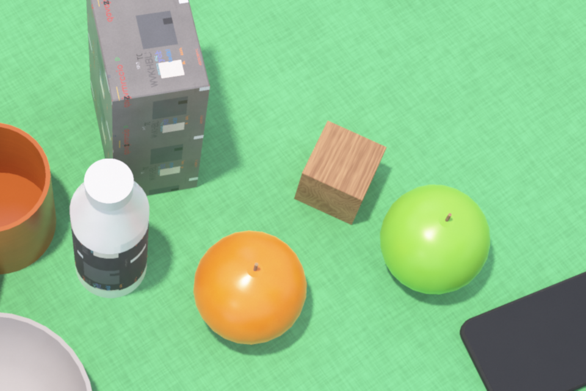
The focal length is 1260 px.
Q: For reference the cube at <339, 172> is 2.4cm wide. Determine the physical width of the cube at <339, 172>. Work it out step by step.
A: True size ≈ 2.4 cm, as given
So the width is 2.4 cm.
